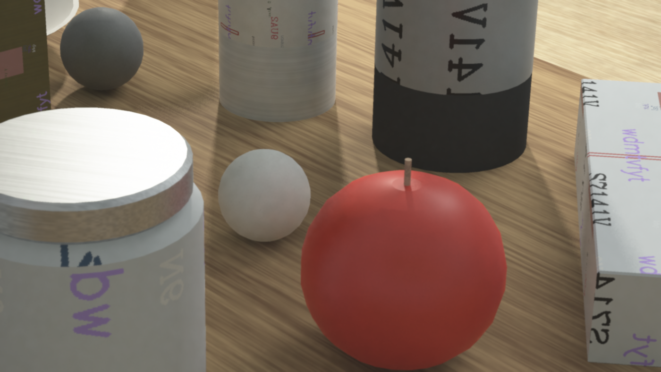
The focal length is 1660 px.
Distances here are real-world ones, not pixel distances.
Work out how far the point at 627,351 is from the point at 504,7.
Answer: Estimated: 189 mm.
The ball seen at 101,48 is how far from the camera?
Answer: The ball seen at 101,48 sits about 836 mm away.
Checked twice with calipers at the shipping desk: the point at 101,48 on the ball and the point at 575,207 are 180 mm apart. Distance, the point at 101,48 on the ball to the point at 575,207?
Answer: 180 mm, going by the figure you gave.
